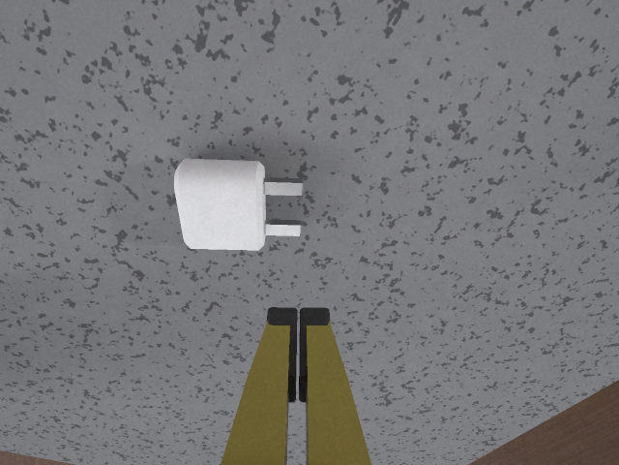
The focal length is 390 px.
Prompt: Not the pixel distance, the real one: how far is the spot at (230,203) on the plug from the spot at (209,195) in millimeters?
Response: 9

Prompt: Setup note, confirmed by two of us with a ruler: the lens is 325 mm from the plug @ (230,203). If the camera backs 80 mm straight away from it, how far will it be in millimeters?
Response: 405

